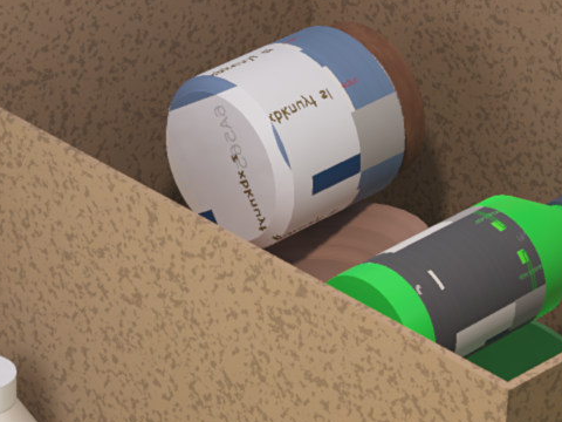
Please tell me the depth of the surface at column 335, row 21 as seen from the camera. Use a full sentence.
The camera depth at the surface at column 335, row 21 is 1529 millimetres.

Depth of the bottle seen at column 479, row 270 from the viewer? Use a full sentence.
The range from the camera to the bottle seen at column 479, row 270 is 1263 millimetres.

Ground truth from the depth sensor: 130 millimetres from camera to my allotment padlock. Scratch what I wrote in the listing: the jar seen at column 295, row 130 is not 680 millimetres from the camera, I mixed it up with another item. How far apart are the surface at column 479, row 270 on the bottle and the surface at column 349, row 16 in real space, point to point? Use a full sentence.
The surface at column 479, row 270 on the bottle and the surface at column 349, row 16 are 291 millimetres apart.

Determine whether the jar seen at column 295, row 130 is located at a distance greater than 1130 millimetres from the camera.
Yes

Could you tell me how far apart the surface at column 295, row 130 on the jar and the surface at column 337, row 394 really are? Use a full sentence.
The straight-line distance between the surface at column 295, row 130 on the jar and the surface at column 337, row 394 is 217 millimetres.

